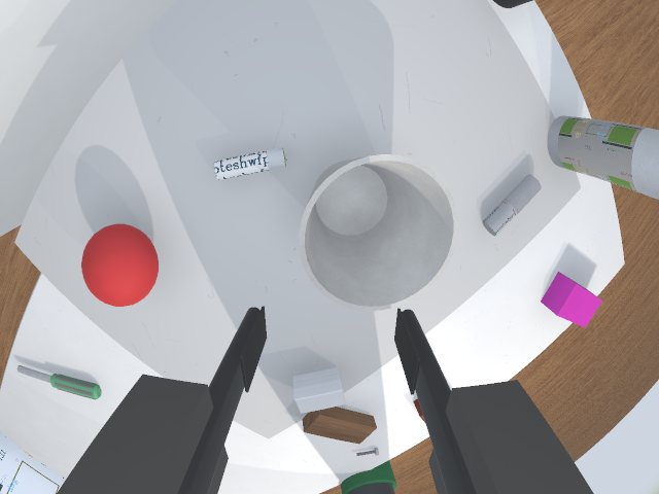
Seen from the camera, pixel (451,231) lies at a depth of 17 cm.
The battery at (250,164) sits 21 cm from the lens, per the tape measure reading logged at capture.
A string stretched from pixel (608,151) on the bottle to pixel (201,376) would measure 42 cm.
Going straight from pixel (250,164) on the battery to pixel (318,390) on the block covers 21 cm.
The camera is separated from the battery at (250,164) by 21 cm.
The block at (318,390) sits 28 cm from the camera.
